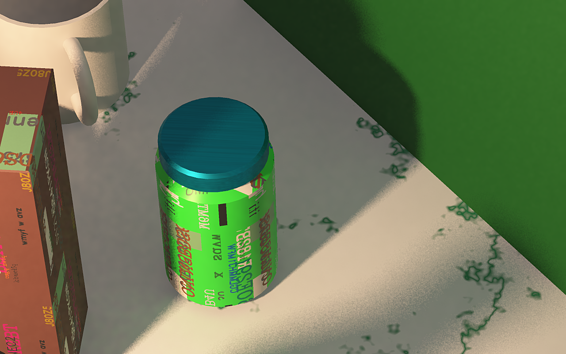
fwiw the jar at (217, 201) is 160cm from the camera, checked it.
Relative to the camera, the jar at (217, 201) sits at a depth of 160cm.
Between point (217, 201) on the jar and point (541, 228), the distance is 26.8cm.
